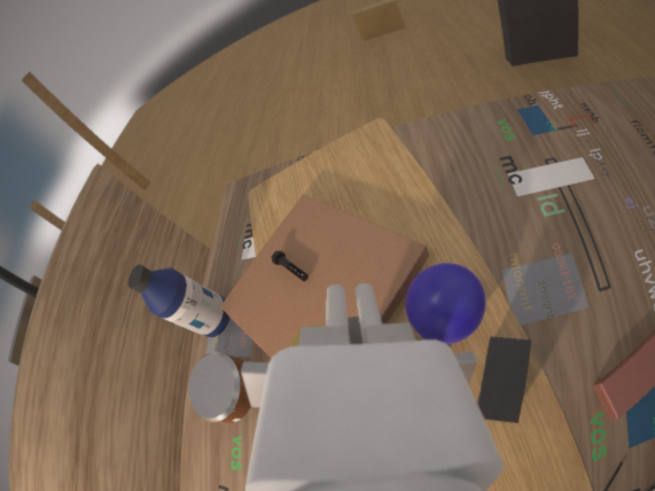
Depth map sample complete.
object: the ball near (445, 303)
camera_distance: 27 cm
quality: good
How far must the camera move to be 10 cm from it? It works out to 17 cm.
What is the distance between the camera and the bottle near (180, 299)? 40.3 cm from the camera.
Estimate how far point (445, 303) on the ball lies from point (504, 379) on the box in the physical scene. It comes to 8.8 cm.
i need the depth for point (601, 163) 32.3 cm from the camera.
